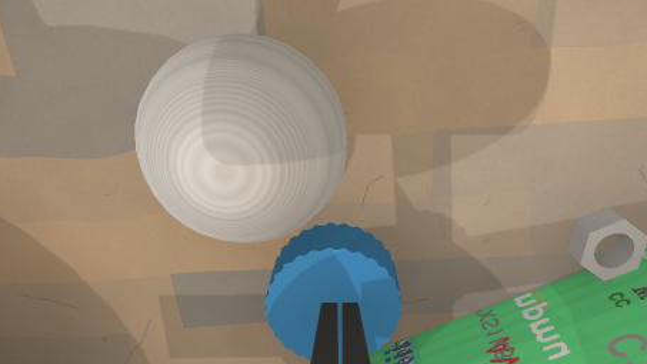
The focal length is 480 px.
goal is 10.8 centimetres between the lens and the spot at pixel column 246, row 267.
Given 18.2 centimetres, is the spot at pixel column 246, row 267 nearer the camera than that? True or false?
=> True
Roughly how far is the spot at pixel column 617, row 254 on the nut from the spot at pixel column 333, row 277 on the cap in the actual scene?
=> 7.9 centimetres
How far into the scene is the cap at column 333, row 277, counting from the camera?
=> 12 centimetres
